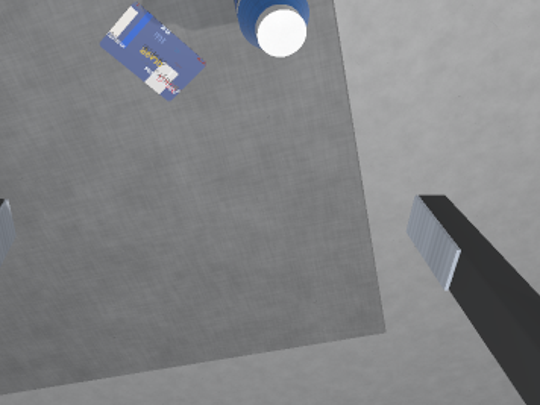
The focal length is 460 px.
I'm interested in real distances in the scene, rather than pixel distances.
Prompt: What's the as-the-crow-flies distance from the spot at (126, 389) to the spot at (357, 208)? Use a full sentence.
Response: The direct distance between the spot at (126, 389) and the spot at (357, 208) works out to 78.7 in.

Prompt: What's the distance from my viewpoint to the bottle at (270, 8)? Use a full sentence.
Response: The z-distance from the camera to the bottle at (270, 8) is 10.6 in.

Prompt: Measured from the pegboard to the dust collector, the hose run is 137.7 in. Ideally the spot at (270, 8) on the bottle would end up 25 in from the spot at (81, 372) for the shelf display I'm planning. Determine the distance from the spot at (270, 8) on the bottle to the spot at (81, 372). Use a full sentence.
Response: The spot at (270, 8) on the bottle and the spot at (81, 372) are 23.7 in apart.

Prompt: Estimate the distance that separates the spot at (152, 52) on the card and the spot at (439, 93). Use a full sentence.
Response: The distance from the spot at (152, 52) on the card to the spot at (439, 93) is 47.1 in.

